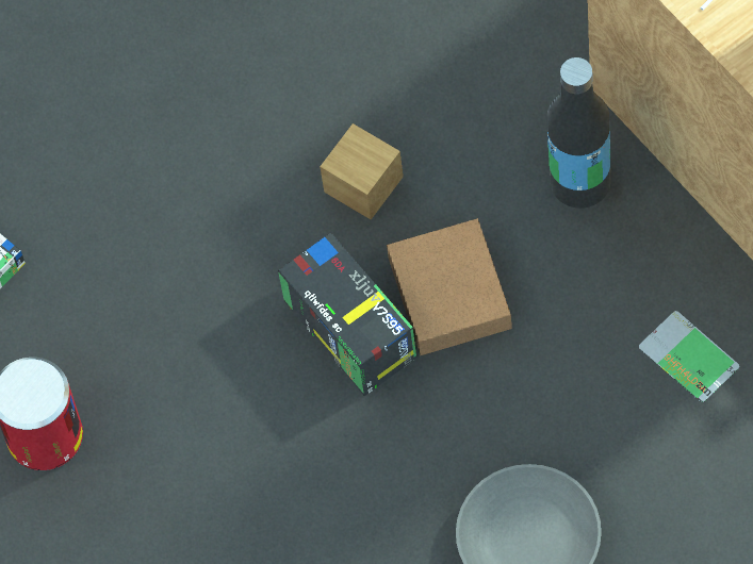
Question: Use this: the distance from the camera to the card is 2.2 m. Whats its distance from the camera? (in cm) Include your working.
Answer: Distance = 220.0 cm (from the question)
There's nothing to calculate: the depth is 220.0 cm.
